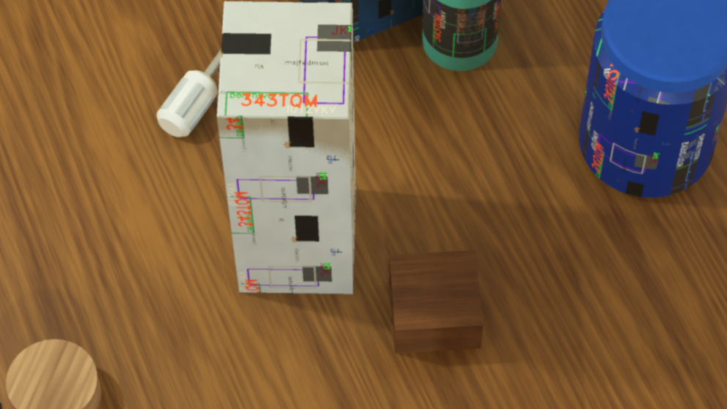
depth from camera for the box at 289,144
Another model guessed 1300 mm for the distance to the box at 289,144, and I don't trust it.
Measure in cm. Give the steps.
Physical span ≈ 7.0 cm
Edges: (221, 147), (354, 147)
Apparent span = 354 - 221 = 133 px
Focal length ≈ 2100 px
Distance from the camera = focal length · physical span / apparent span = 2100 · 7.0 / 133 = 110.5 cm
